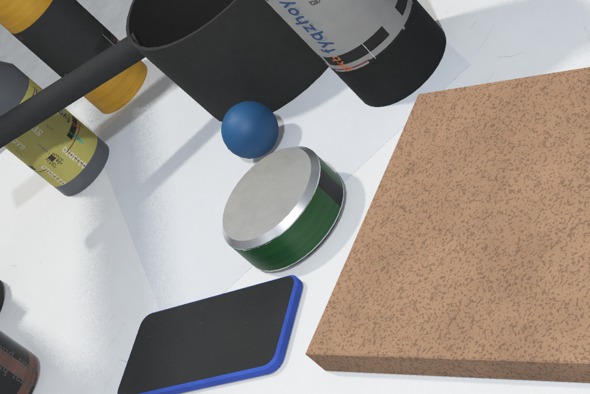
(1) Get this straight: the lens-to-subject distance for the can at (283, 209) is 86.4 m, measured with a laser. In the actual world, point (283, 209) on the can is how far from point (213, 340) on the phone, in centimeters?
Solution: about 9.9 cm
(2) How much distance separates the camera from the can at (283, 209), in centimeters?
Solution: I think there's been a mix-up: it looks like 86.4 cm, not 86.4 m.
